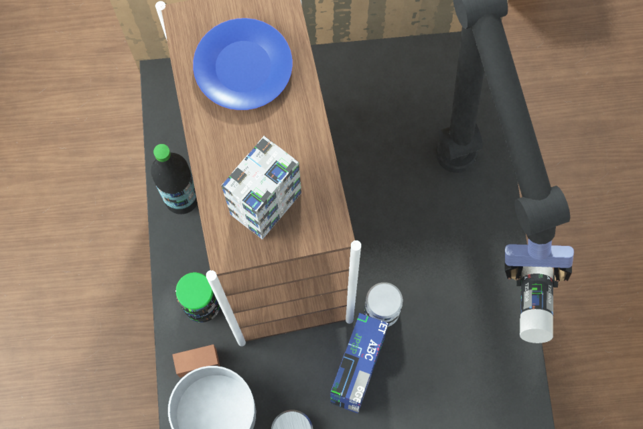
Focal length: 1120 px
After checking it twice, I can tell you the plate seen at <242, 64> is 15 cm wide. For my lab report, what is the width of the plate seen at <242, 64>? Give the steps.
True size ≈ 15.0 cm (given)
There's nothing to calculate: the width is 15.0 cm.
